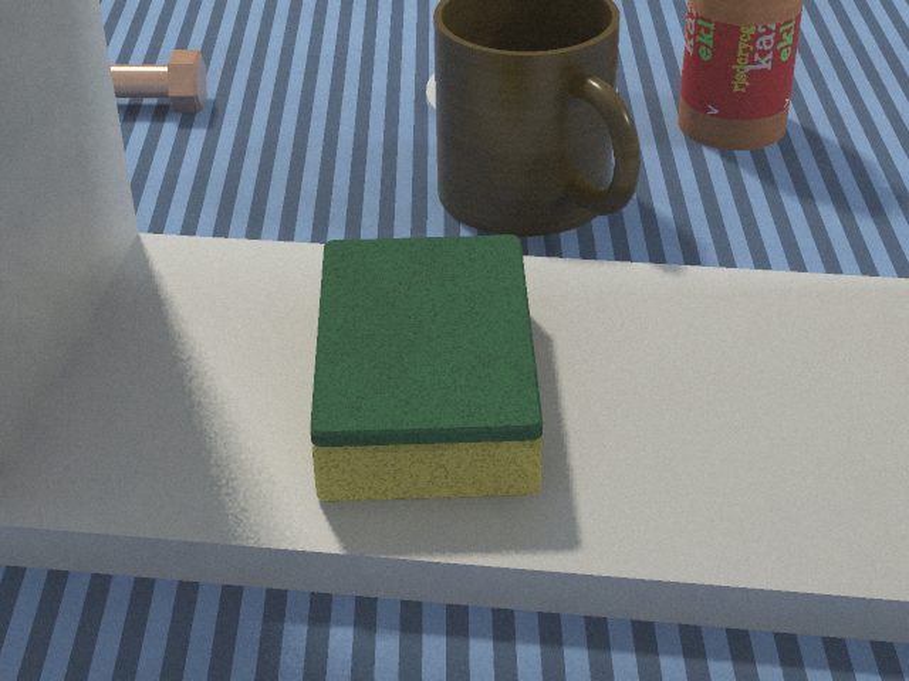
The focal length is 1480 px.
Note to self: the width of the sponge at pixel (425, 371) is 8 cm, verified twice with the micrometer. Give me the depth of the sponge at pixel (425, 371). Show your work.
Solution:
True size = 8.0 cm (your figure)
Endpoints: (314, 371), (534, 364)
Apparent size = √((534 − 314)² + (371 − 364)²) = 220 px
Distance from the camera = focal length × true size / apparent size = 1480 × 8.0 / 220 = 53.8 cm
